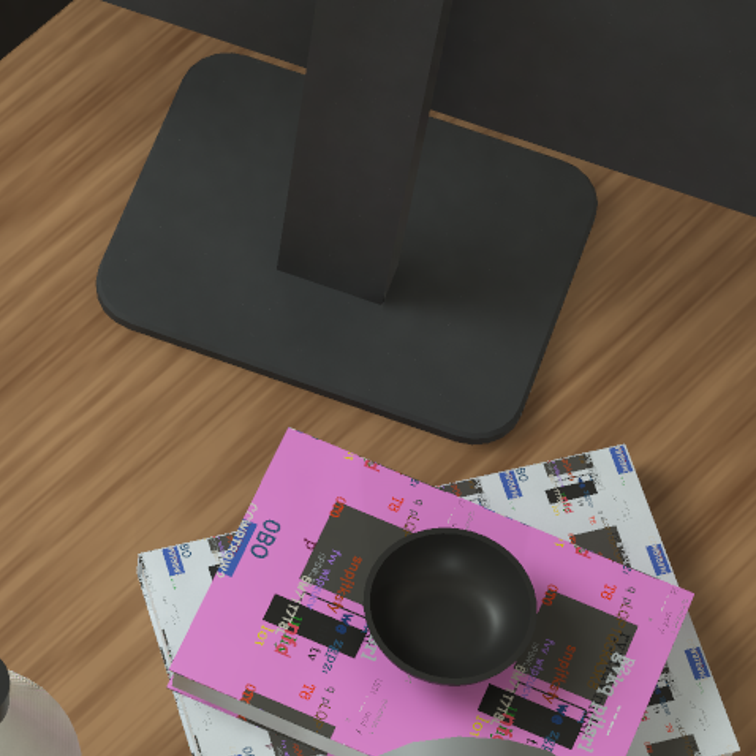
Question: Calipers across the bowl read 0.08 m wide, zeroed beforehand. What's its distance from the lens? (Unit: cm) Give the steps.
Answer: Physical size = 8.0 cm (given)
Edge pixels: (364, 607), (536, 607)
Size in pixels = 536 - 364 = 172 px
Focal length: about 3560 px
Depth = focal length * physical size / size in pixels = 3560 * 8.0 / 172 = 165.6 cm
